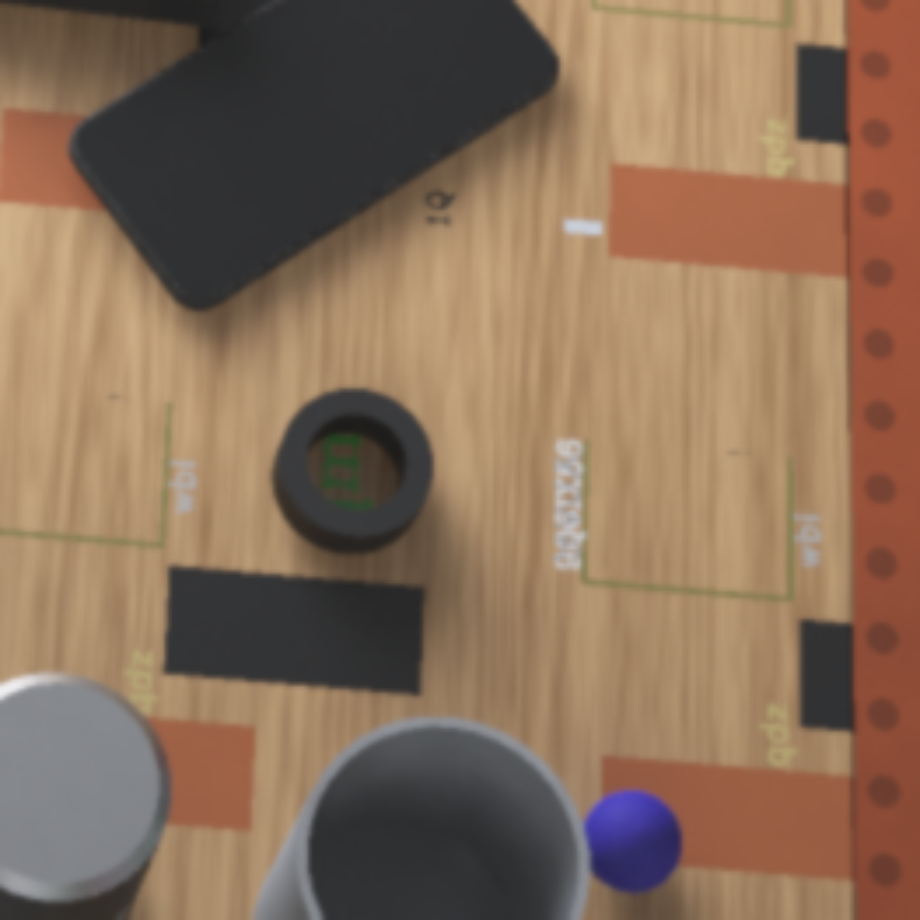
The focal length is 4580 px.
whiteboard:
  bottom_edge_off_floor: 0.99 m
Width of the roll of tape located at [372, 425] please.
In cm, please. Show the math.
Distance ≈ 144.7 cm
Edge pixels: (285, 438), (420, 505)
Apparent span = sqrt((420 - 285)^2 + (505 - 438)^2) = 151 px
Real span = distance * apparent span / focal length = 144.7 * 151 / 4580 = 4.8 cm
